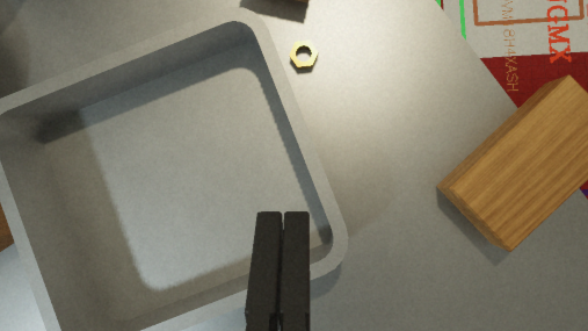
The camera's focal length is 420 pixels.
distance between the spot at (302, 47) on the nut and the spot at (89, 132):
149 mm
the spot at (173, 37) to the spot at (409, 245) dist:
188 mm
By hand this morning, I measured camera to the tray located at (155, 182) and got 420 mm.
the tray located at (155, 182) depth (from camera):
420 mm
